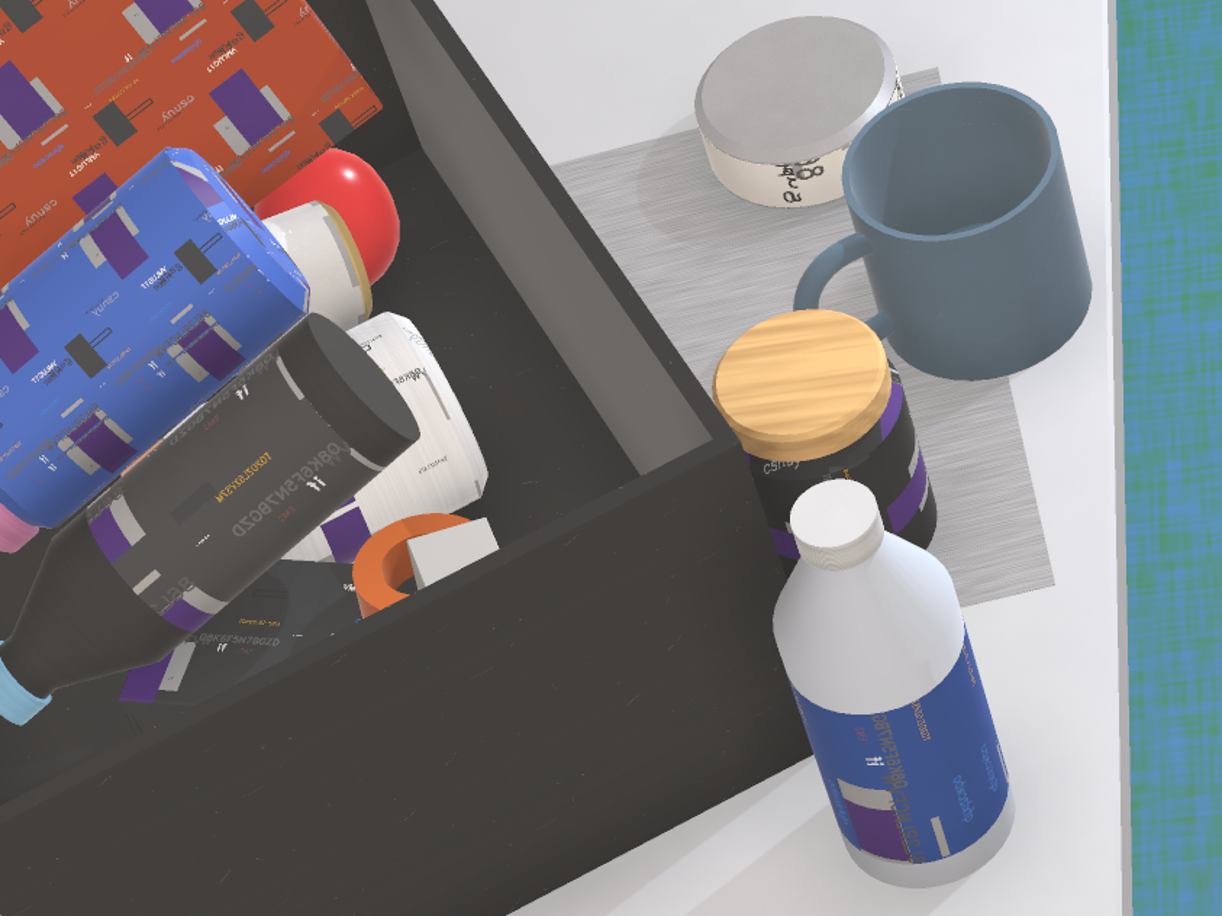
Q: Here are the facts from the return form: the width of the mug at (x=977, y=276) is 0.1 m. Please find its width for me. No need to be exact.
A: 0.1 m
